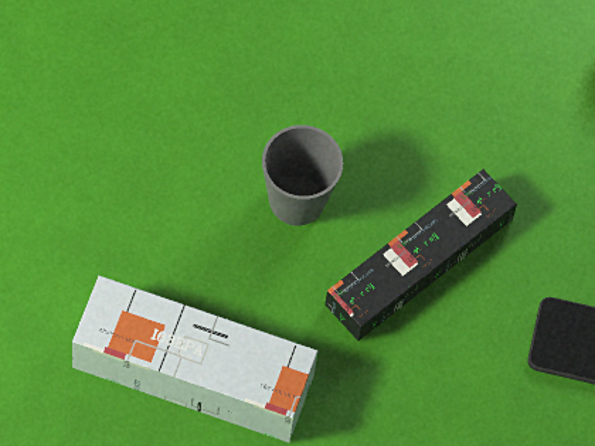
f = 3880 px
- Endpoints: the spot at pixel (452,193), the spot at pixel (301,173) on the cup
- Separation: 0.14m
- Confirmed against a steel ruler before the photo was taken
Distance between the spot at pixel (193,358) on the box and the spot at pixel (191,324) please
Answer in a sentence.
The direct distance between the spot at pixel (193,358) on the box and the spot at pixel (191,324) works out to 0.03m.
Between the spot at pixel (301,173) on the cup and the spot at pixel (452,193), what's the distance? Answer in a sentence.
From the spot at pixel (301,173) on the cup to the spot at pixel (452,193) it is 0.14m.
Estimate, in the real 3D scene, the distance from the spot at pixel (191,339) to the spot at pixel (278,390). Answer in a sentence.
A string stretched from the spot at pixel (191,339) to the spot at pixel (278,390) would measure 0.09m.
